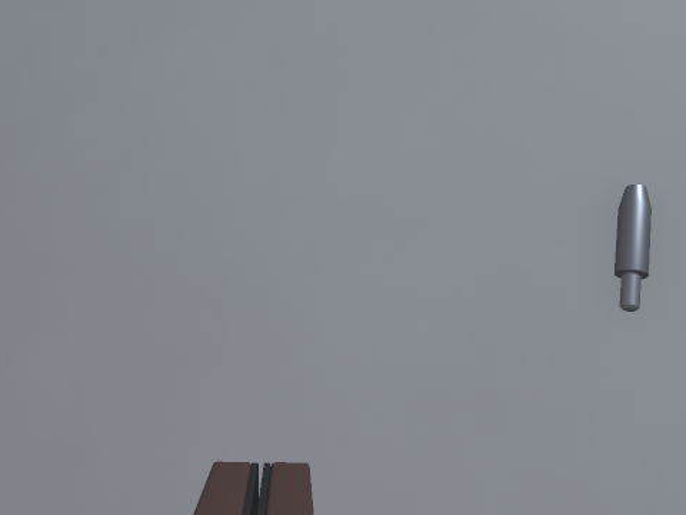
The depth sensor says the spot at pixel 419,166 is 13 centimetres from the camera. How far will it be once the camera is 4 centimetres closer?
Going by the figure you gave, it's 9 centimetres.
